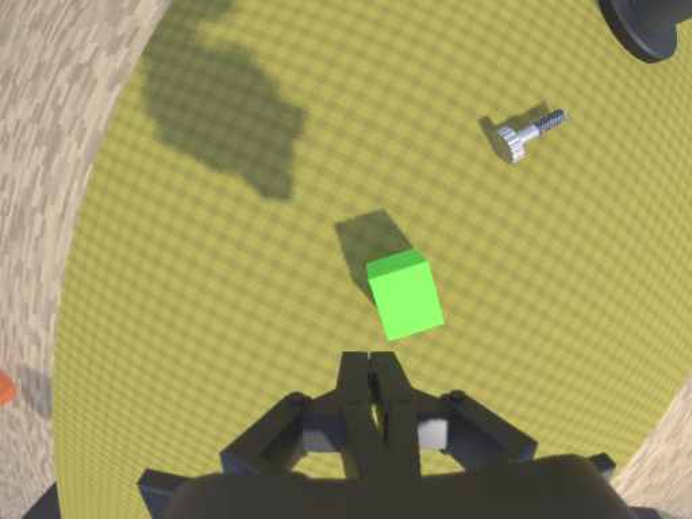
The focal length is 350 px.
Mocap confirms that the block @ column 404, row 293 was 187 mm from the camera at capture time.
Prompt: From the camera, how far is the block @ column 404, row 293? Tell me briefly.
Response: The answer is 187 mm.

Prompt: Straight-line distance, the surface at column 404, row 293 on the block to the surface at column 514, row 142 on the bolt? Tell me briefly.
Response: It comes to 116 mm.

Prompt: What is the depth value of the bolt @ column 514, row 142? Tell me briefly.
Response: The camera is 191 mm from the bolt @ column 514, row 142.

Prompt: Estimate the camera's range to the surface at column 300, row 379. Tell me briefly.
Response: The depth is 247 mm.

